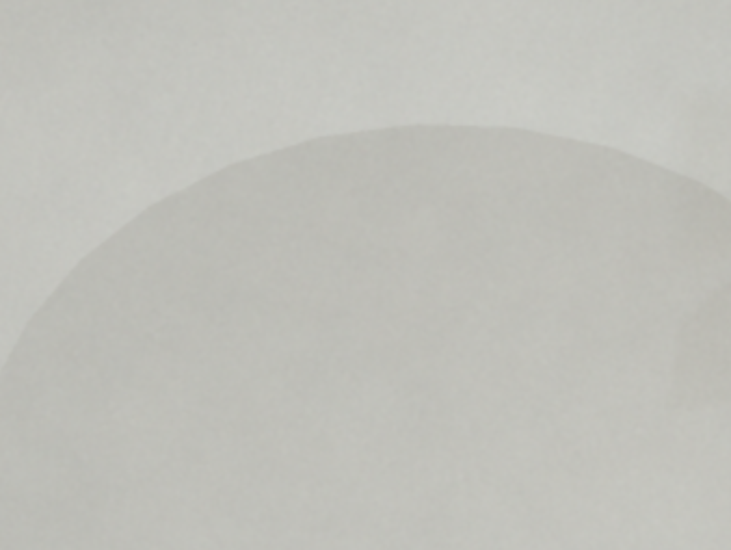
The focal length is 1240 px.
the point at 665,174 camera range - 0.165 metres
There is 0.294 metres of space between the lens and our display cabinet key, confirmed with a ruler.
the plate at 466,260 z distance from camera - 0.173 metres
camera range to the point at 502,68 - 0.158 metres
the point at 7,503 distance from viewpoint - 0.197 metres
